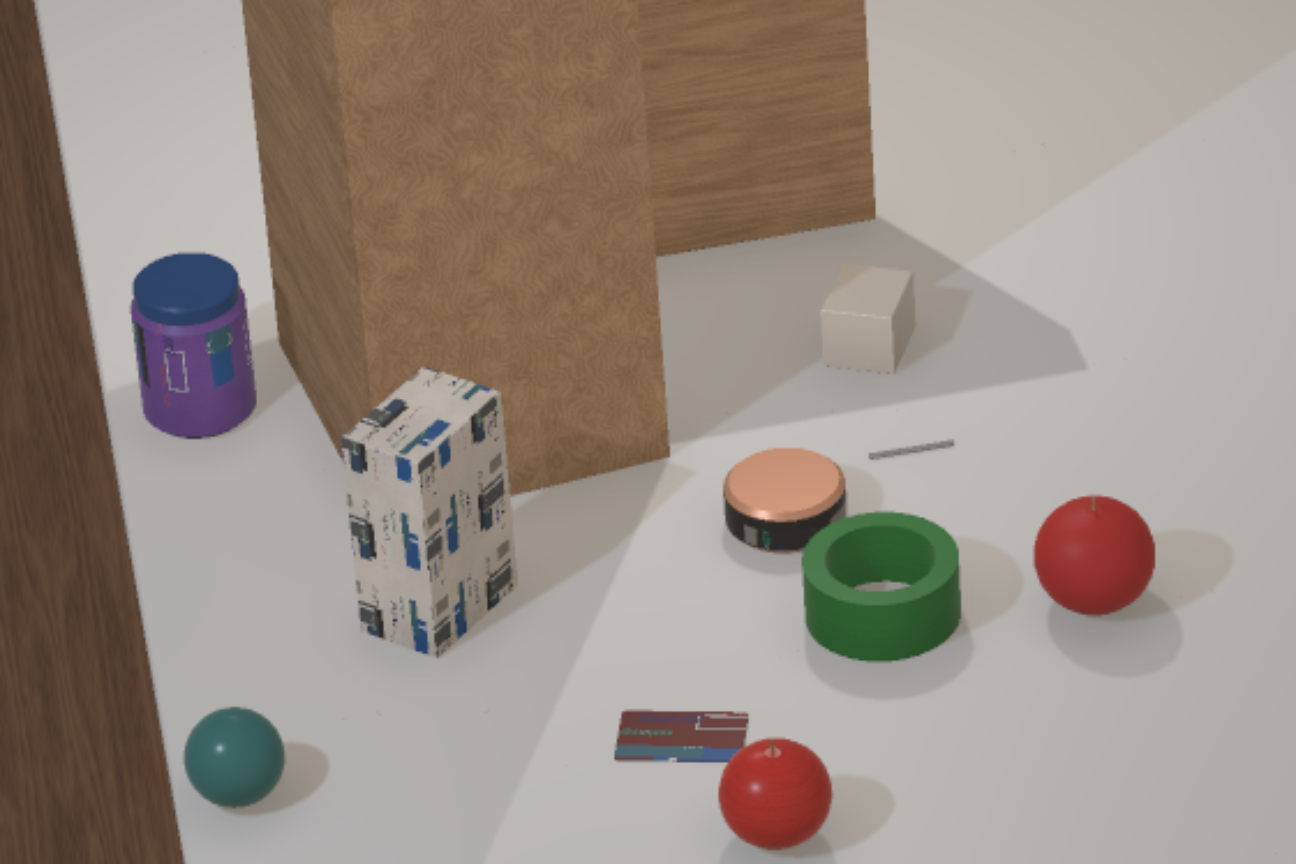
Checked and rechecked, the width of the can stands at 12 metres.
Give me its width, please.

12 metres can't be right. It looks like about 0.08 metres.

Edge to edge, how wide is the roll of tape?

0.1 metres

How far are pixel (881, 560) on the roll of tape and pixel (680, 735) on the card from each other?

0.22 metres

